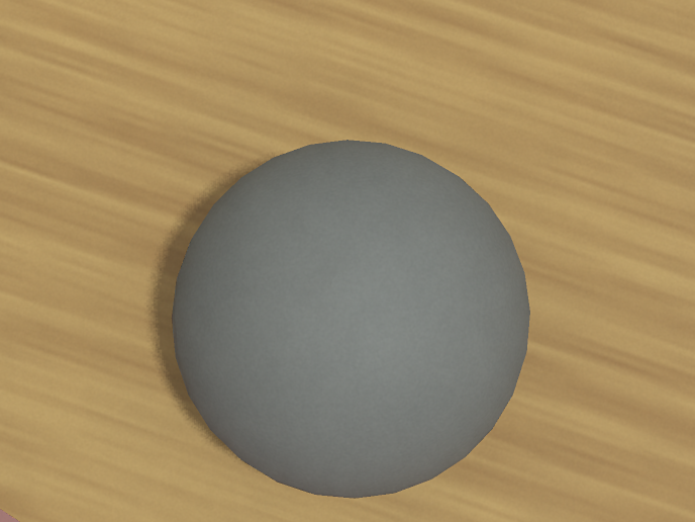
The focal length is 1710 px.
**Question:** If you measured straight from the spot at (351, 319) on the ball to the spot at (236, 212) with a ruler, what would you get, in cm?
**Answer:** 3.1 centimetres

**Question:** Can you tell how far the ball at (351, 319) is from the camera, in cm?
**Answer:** 28.8 centimetres

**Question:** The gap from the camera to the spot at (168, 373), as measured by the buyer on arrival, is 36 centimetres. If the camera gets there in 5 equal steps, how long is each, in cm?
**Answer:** 7.2 centimetres

